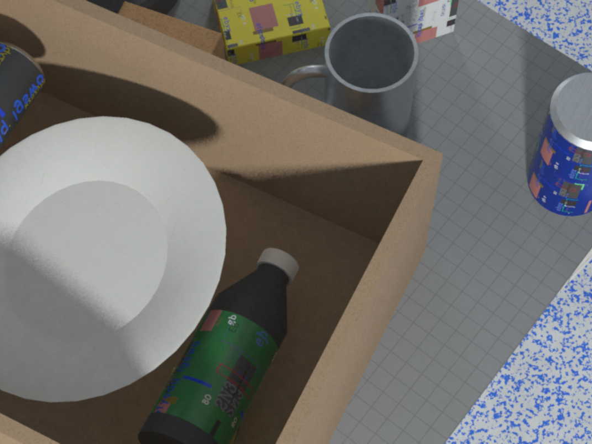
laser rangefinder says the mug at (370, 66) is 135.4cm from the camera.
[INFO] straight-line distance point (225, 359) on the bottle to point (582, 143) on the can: 38.9cm
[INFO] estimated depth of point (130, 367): 111.4cm
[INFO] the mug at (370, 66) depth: 135.4cm
